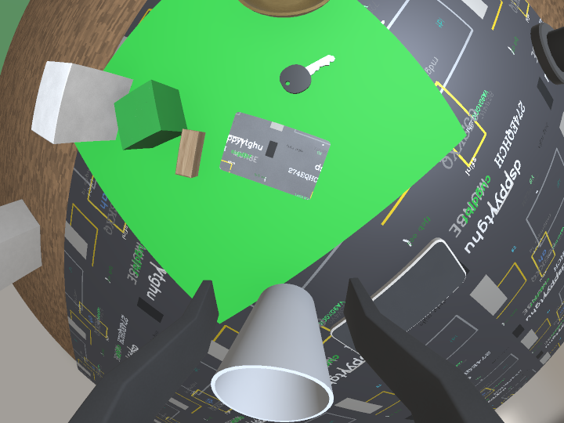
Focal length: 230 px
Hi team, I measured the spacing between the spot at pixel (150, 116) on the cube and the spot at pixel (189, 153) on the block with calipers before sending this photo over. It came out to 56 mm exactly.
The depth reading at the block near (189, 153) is 216 mm.
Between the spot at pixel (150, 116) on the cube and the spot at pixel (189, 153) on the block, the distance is 56 mm.
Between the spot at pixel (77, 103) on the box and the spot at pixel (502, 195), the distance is 505 mm.
